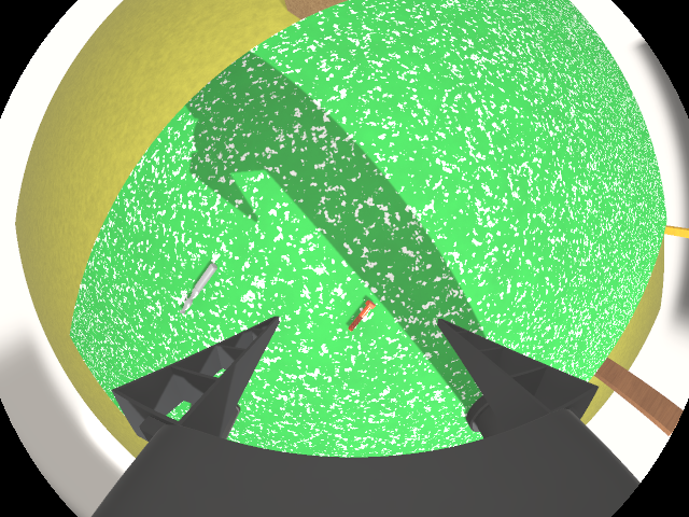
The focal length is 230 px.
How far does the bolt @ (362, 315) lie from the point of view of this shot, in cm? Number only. 23.4
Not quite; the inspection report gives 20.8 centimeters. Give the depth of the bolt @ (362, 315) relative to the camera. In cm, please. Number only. 20.8
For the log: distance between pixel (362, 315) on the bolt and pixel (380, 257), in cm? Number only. 5.5
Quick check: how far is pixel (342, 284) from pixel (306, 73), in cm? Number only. 21.3
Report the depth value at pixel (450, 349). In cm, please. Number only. 22.3
